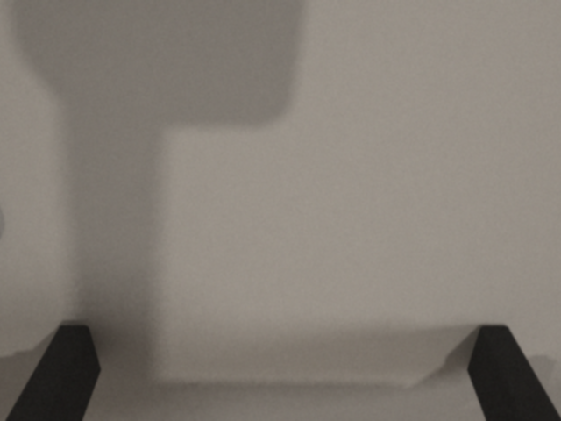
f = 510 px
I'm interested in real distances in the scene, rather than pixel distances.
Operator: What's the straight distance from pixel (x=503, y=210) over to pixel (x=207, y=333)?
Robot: Approx. 6.4 cm
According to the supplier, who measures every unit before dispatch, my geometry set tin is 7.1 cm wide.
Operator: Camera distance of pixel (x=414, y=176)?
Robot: Approx. 8.3 cm
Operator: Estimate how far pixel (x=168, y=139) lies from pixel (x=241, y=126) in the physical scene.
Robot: Approx. 1.2 cm
